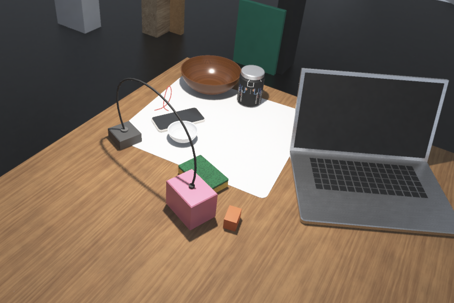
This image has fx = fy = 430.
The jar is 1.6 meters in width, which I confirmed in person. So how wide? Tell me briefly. Roughly 0.073 meters. The 1.6 meters figure must have the wrong number or unit.
